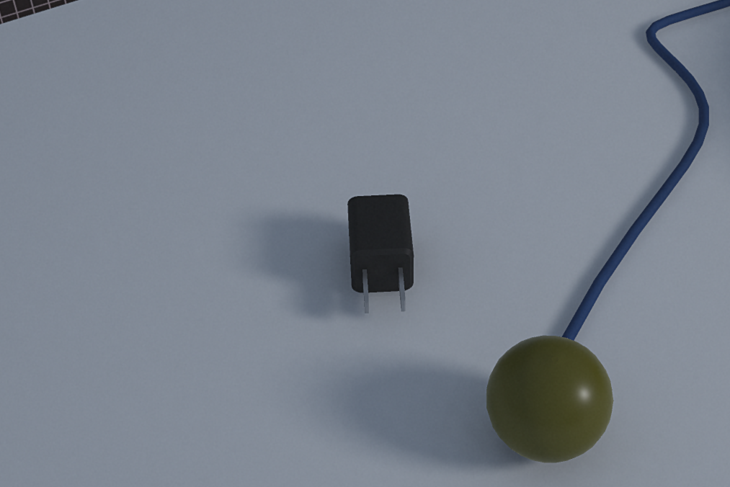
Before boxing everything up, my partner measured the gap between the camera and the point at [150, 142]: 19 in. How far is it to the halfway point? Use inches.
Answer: 9.5
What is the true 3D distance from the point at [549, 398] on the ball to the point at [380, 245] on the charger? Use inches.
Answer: 3.6
